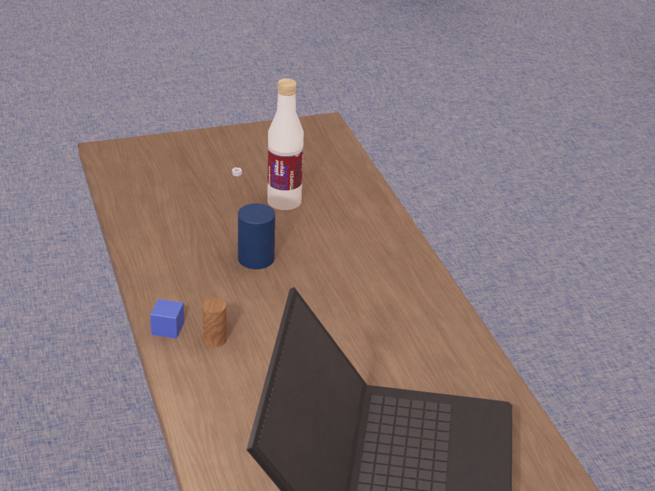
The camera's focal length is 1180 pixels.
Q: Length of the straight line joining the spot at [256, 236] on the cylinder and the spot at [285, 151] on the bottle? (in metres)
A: 0.19
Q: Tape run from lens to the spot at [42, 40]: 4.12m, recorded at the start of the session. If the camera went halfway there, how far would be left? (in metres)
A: 2.06
